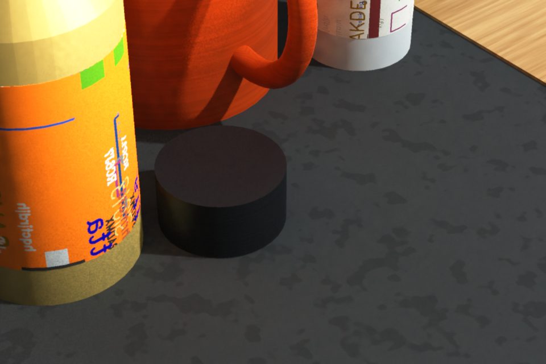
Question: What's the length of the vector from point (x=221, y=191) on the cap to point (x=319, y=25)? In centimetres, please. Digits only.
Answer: 11.4

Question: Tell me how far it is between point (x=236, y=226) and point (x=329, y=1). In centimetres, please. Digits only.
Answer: 11.9

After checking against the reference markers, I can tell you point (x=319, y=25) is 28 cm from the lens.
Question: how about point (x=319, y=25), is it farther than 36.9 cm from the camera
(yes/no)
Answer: no

